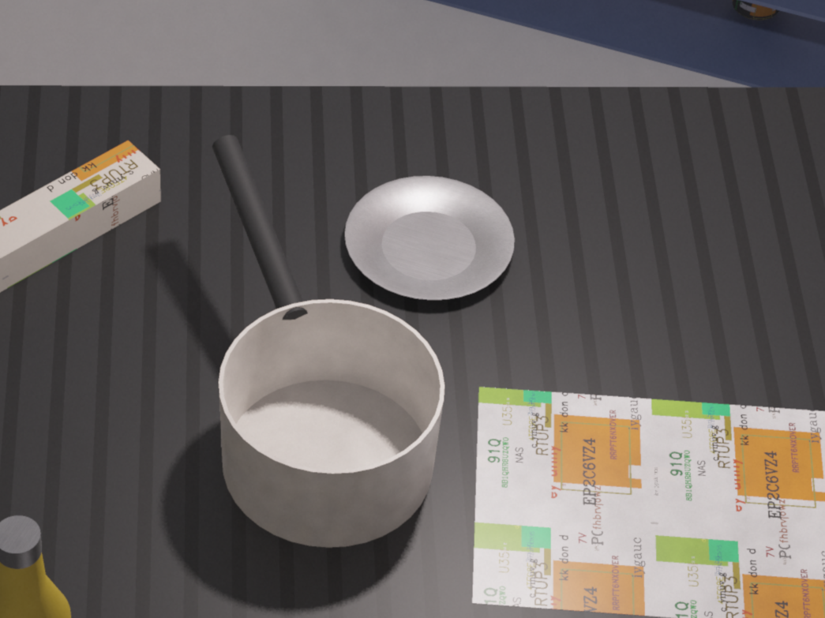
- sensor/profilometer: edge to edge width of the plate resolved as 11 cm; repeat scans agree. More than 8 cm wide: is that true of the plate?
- Yes.
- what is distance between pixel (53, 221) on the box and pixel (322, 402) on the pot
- Roughly 21 cm.
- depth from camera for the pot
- Roughly 150 cm.
